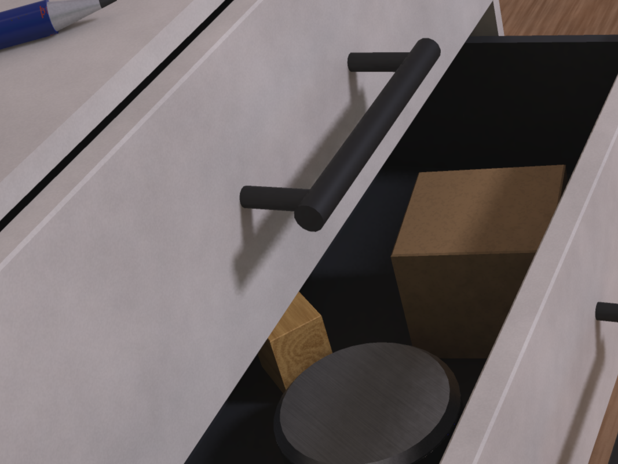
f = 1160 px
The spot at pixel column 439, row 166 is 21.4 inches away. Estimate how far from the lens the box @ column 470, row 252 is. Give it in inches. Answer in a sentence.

The distance between the lens and the box @ column 470, row 252 is 15.8 inches.

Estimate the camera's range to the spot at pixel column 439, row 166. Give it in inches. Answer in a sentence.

Along the camera's viewing axis, the spot at pixel column 439, row 166 is 21.4 inches out.

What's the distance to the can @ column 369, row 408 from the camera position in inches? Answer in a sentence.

The can @ column 369, row 408 is at a depth of 15.1 inches.

